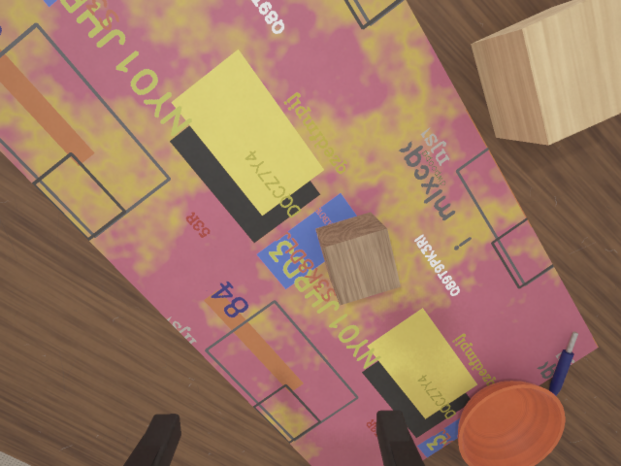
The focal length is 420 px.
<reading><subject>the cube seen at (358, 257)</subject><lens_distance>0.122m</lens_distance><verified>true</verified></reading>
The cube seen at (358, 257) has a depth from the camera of 0.122m.
